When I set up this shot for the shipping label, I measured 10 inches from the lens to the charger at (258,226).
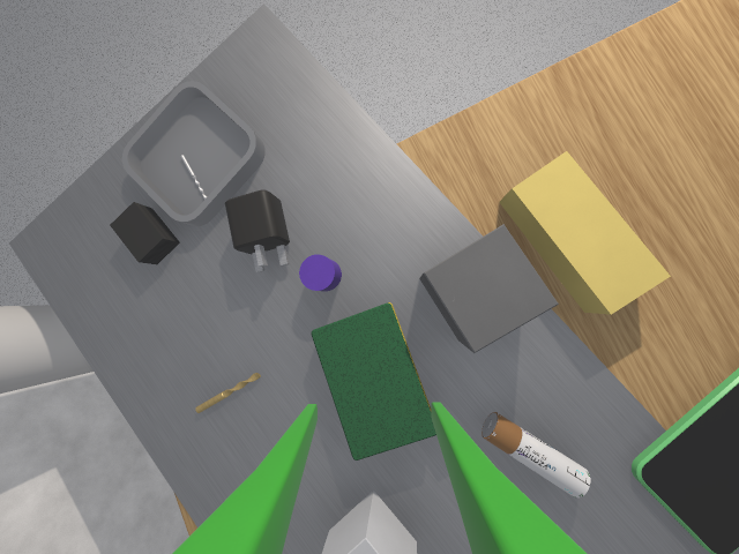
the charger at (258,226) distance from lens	10 inches.
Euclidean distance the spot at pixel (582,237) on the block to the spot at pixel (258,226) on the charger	10 inches.
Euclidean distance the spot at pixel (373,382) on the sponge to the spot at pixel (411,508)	4.7 inches.
